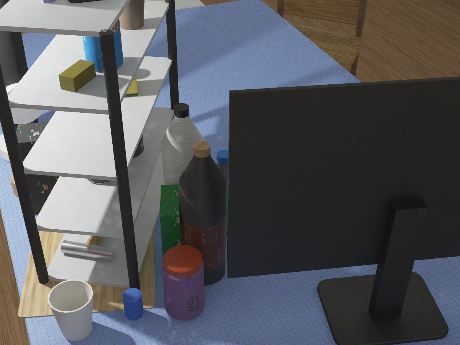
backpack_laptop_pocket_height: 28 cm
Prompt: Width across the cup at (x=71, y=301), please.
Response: I'd put it at 7.1 cm.

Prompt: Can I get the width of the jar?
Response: Looks like 7.4 cm.

